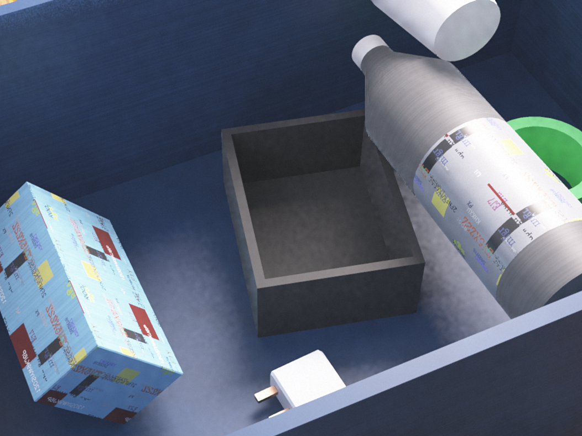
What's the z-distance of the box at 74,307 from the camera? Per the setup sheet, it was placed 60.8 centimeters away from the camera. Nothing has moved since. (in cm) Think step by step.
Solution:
Distance ≈ 60.8 cm (from the question)
So the depth is 60.8 cm.
